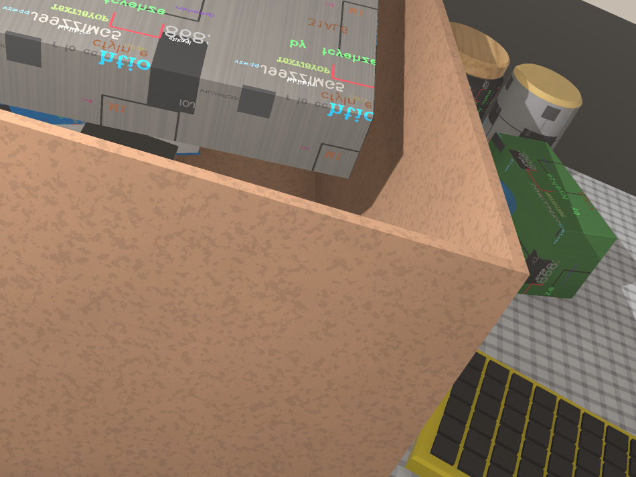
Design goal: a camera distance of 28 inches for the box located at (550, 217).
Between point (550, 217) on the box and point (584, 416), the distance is 7 inches.
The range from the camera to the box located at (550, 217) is 27 inches.
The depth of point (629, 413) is 25 inches.
